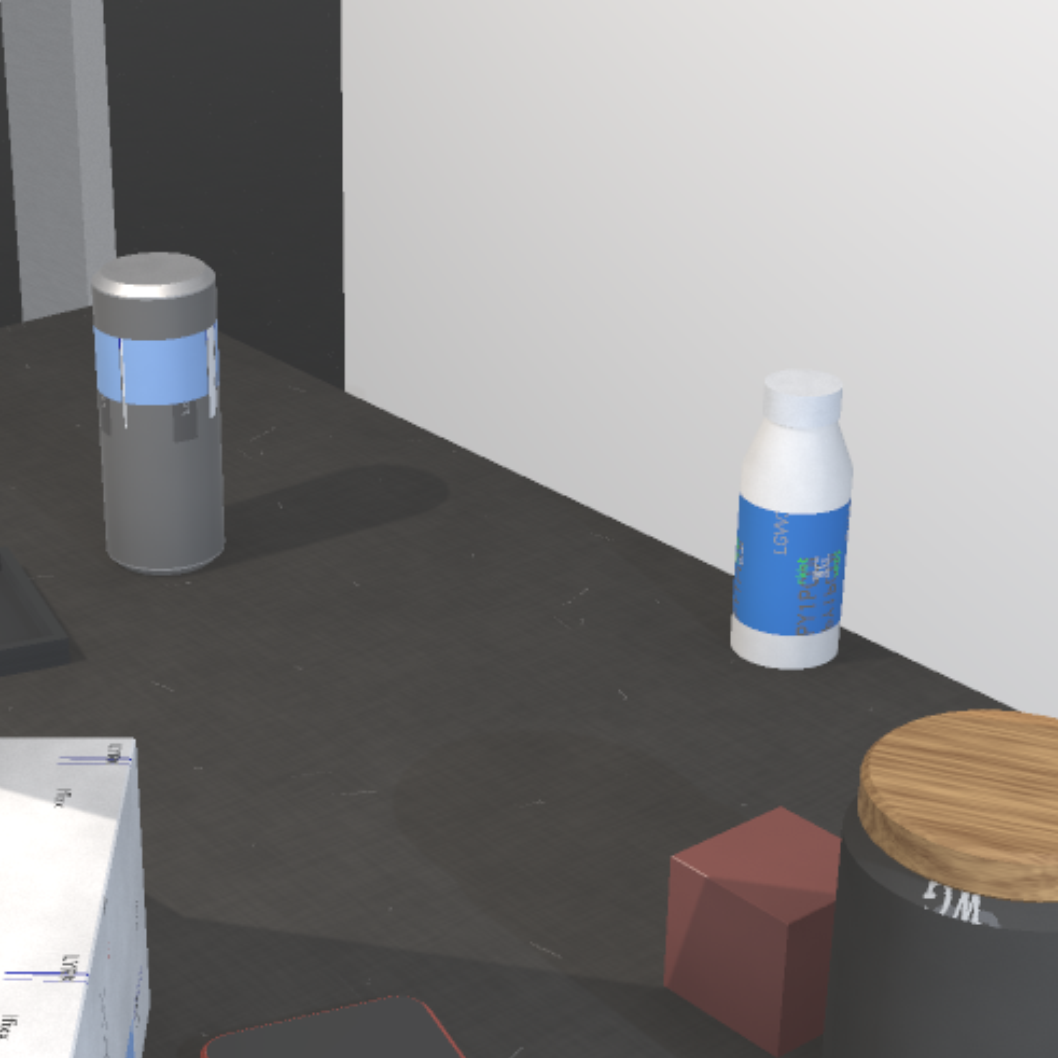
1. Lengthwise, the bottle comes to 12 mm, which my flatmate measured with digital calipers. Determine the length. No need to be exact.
12 mm can't be right. It looks like about 12 centimeters.
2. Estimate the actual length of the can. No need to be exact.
14 centimeters
